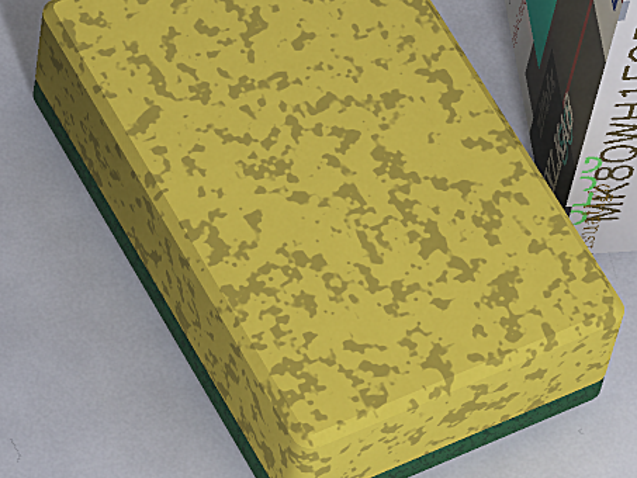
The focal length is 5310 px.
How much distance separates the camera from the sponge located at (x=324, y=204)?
approx. 1.014 metres
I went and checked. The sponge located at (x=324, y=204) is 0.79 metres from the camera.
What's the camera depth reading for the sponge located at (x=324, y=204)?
0.79 metres
